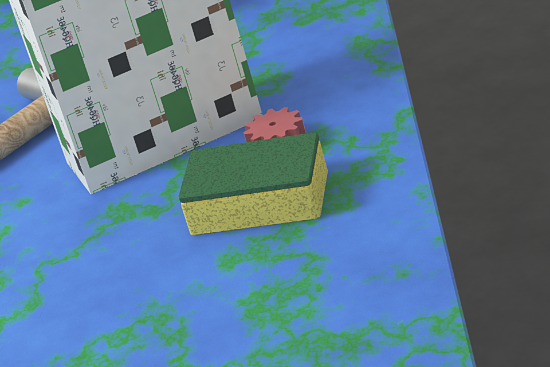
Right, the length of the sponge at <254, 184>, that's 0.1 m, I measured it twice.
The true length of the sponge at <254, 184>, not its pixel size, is 0.1 m.
